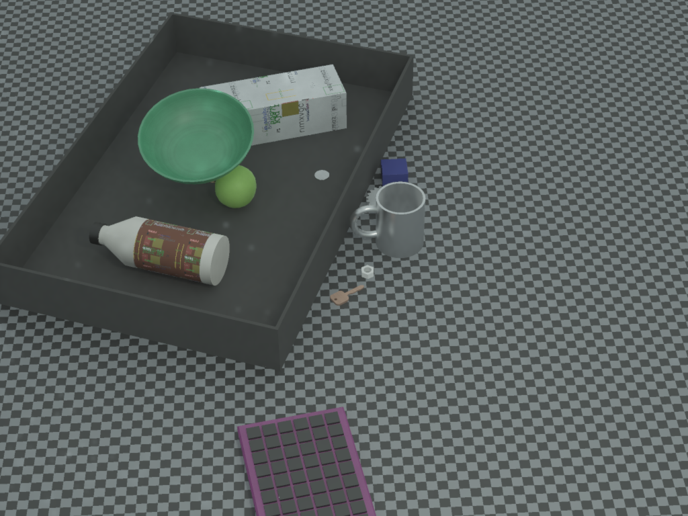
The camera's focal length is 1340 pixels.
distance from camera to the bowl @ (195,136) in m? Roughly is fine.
1.9 m
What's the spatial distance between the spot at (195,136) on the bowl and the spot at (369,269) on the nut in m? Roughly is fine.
0.3 m
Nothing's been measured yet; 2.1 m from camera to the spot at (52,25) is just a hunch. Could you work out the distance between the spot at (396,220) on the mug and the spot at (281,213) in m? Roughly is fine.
0.2 m
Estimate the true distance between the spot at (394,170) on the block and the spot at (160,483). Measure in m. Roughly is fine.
0.6 m
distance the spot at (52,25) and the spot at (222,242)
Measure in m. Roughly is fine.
0.7 m
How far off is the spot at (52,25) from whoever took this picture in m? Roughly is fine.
2.2 m
